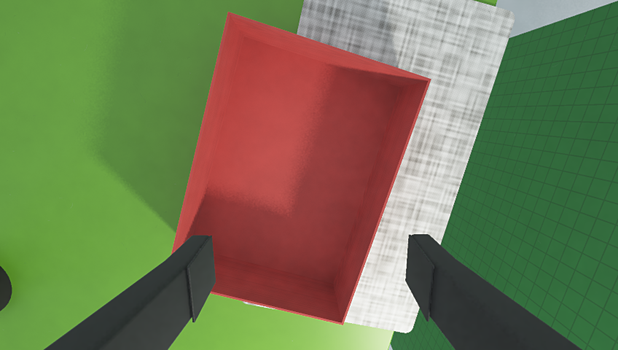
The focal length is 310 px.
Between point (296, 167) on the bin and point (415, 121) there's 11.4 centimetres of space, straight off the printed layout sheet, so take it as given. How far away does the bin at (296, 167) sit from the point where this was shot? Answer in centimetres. About 29.2 centimetres
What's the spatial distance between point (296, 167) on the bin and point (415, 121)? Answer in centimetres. 11.4 centimetres
